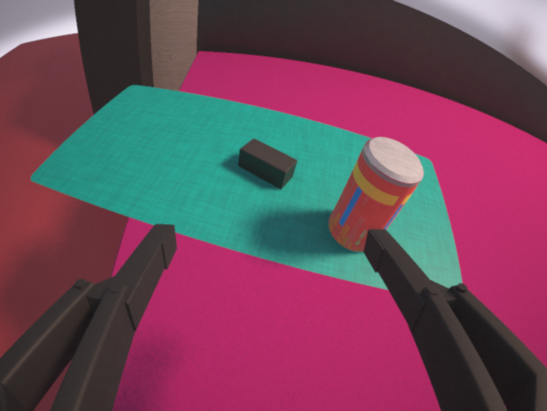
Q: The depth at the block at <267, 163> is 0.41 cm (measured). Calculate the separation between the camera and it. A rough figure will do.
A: I think there's been a mix-up: it looks like 35 cm, not 0.41 cm.
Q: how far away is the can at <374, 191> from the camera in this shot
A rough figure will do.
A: Somewhere near 25 cm.
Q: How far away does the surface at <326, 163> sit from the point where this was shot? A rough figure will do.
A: The surface at <326, 163> sits about 42 cm away.
